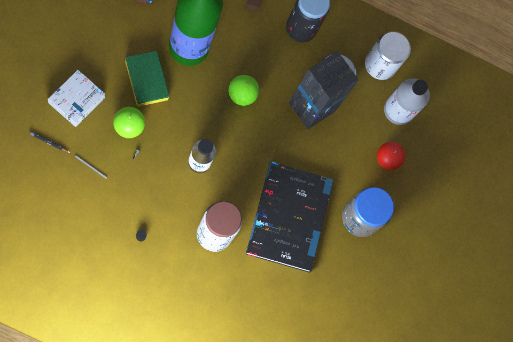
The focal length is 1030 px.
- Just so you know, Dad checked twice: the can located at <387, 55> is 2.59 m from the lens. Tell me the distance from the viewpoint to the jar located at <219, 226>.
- roughly 2.35 m
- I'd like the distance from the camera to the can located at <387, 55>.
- 2.59 m
